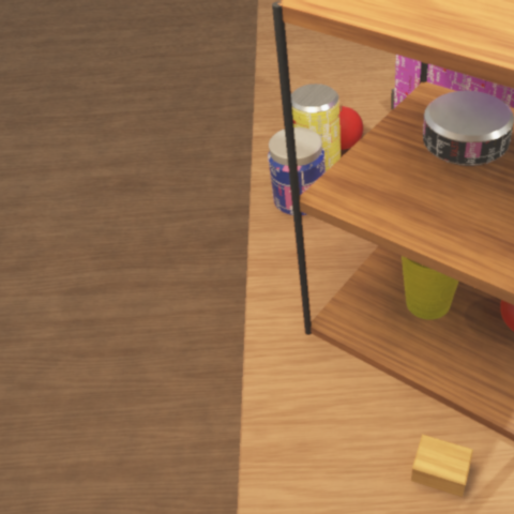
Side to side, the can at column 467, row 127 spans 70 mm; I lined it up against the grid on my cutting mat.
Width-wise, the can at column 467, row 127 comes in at 70 mm.
